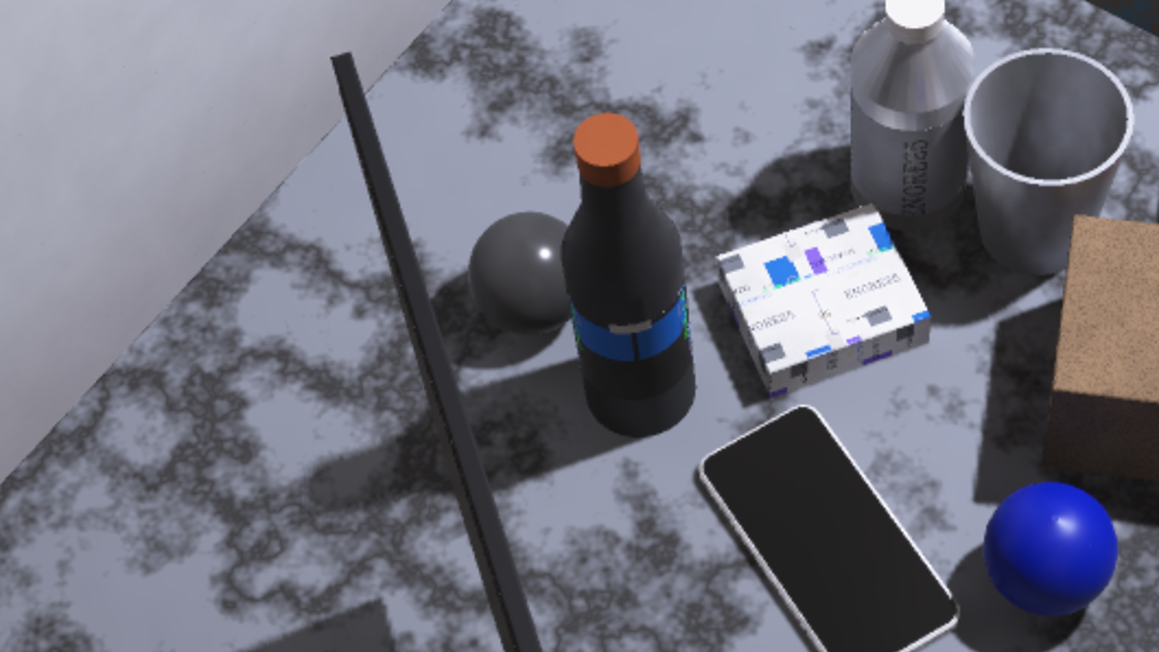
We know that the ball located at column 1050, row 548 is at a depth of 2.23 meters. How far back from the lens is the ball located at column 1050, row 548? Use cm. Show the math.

Distance from the camera ≈ 223.0 cm (your figure)
There's nothing to calculate: the depth is 223.0 cm.
